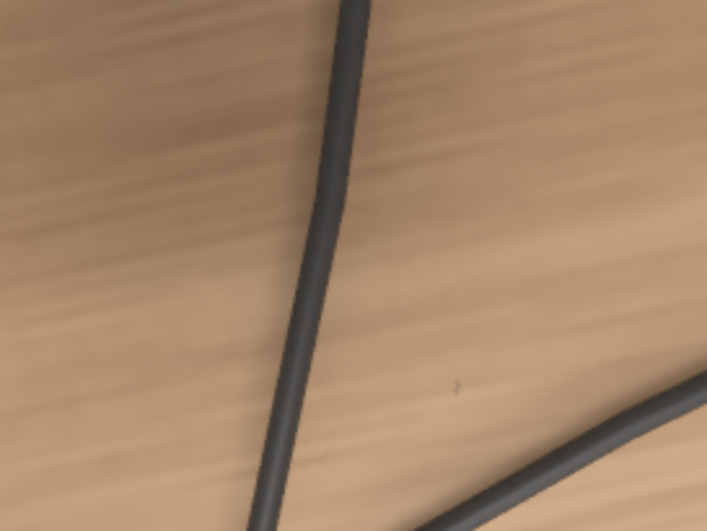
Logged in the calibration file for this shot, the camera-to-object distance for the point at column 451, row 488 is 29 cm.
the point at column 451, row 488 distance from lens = 29 cm
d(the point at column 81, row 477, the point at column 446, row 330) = 7.6 cm
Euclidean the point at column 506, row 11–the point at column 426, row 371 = 6.8 cm
